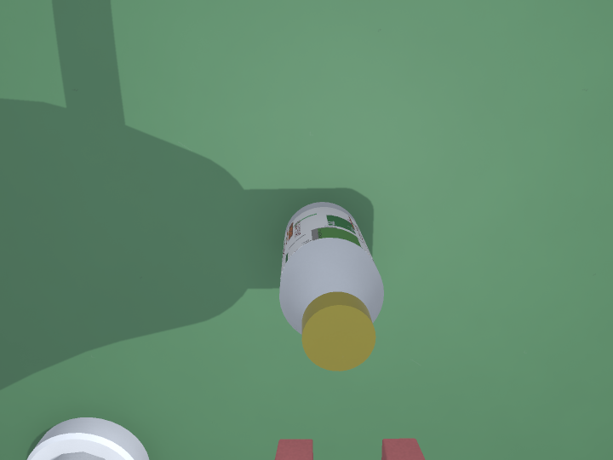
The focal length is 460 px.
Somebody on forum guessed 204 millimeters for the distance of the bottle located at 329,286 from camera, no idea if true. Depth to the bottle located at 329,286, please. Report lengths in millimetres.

201 mm.

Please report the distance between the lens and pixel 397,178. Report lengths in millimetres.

308 mm.

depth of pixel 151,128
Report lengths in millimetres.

296 mm.

